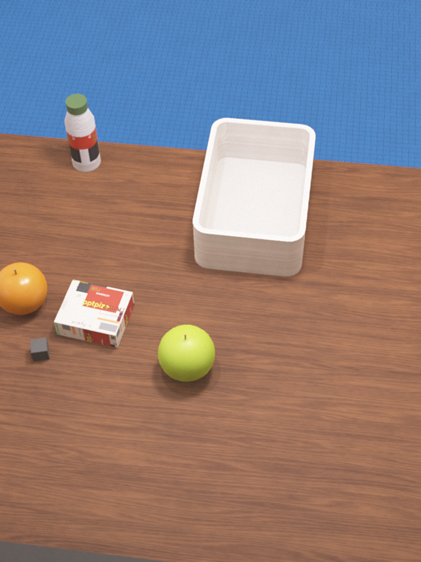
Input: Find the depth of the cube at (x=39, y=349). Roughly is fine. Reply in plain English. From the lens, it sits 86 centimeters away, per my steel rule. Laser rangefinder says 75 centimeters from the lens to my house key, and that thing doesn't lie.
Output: The distance between the lens and the cube at (x=39, y=349) is 86 centimeters.
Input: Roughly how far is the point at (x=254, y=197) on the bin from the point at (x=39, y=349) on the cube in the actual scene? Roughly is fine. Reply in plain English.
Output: Measured in 3D, the distance from the point at (x=254, y=197) on the bin to the point at (x=39, y=349) on the cube is 28 centimeters.
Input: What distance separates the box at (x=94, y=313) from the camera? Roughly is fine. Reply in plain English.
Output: Along the camera's viewing axis, the box at (x=94, y=313) is 87 centimeters out.
